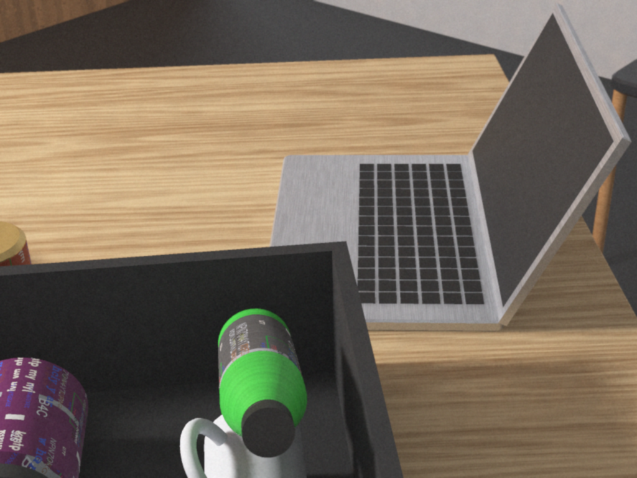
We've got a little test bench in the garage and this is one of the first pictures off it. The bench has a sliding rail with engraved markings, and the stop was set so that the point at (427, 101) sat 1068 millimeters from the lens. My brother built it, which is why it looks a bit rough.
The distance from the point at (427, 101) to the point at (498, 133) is 208 millimeters.
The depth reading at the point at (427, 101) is 1068 millimeters.
